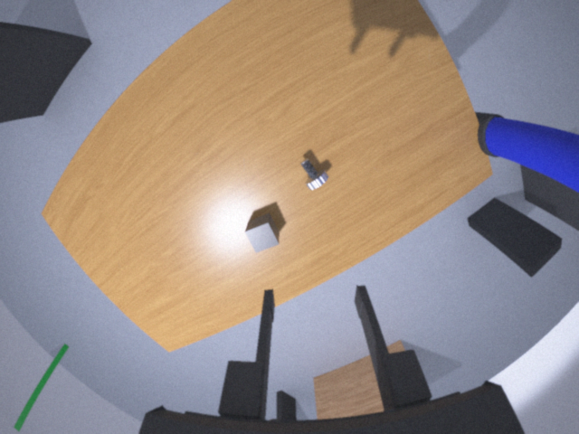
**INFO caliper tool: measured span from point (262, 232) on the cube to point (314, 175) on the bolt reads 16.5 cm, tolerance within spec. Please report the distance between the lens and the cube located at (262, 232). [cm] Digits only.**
54.6

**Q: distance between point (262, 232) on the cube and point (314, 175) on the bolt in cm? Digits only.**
16.5

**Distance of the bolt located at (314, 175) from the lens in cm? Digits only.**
52.2

